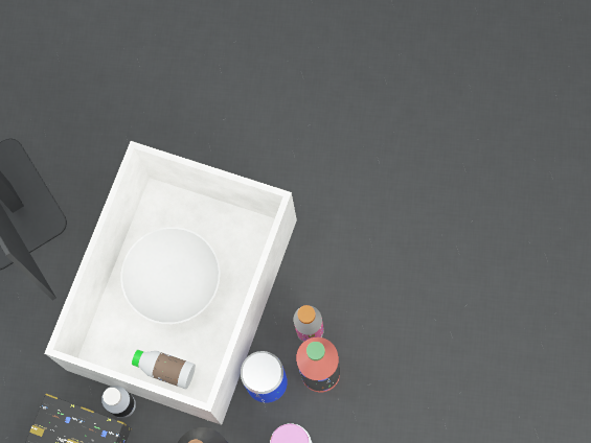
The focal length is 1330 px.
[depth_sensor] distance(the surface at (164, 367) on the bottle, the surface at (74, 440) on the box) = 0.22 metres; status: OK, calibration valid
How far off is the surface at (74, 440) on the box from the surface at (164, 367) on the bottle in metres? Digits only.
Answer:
0.22
